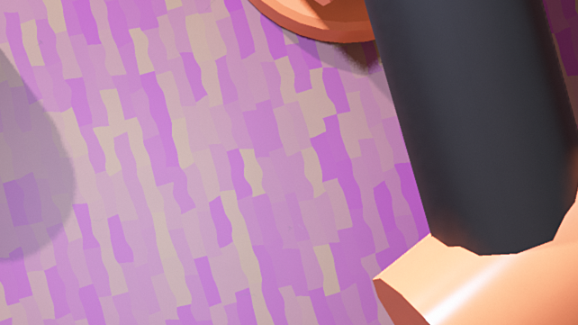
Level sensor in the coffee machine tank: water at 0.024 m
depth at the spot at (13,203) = 2.96 m.
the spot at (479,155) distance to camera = 2.6 m.
